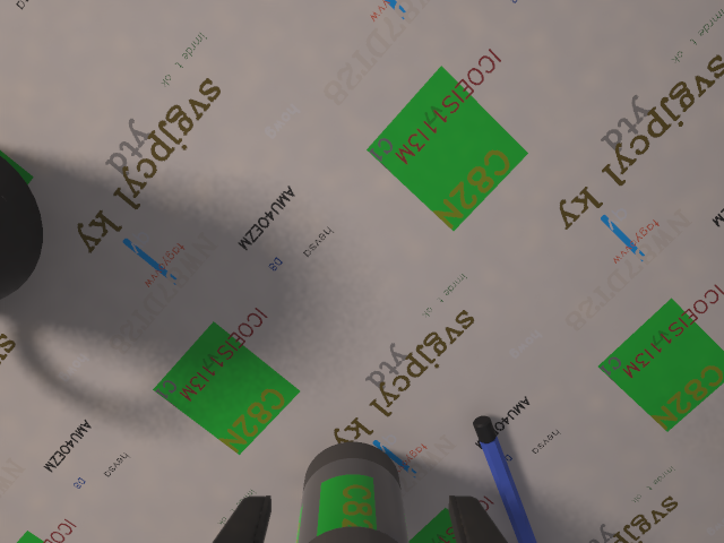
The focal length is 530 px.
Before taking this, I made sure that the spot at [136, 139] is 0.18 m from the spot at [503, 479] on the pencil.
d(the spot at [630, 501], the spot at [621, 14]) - 0.182 m.
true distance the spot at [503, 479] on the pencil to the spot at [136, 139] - 0.18 m.
